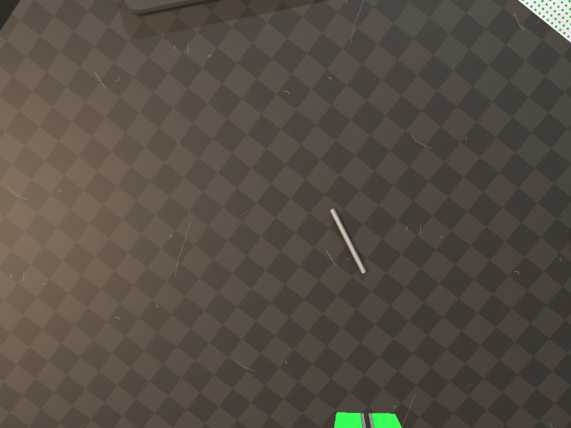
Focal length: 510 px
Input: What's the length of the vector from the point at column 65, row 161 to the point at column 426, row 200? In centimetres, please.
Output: 24cm.
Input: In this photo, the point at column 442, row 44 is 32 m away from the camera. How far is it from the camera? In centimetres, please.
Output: It looks closer to 32cm, so I'd double-check that 32 m.
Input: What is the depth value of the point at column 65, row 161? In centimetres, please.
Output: 35cm.
